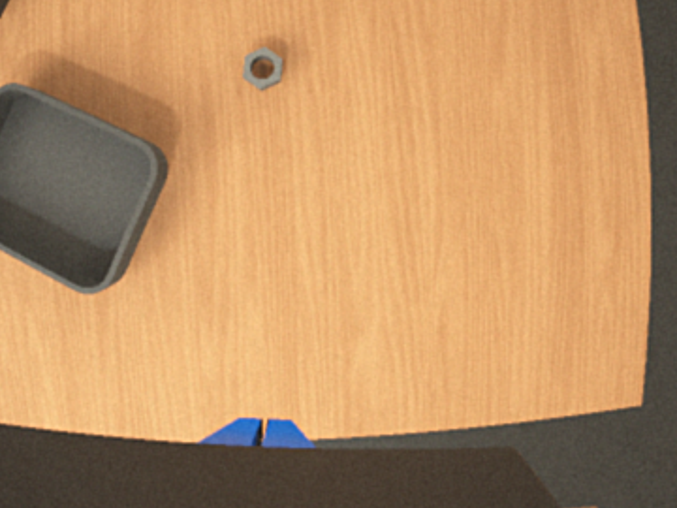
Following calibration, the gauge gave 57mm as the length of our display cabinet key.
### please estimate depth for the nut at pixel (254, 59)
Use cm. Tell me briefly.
Roughly 39.9 cm.

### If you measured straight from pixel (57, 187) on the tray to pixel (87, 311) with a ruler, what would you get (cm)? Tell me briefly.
About 9.6 cm apart.

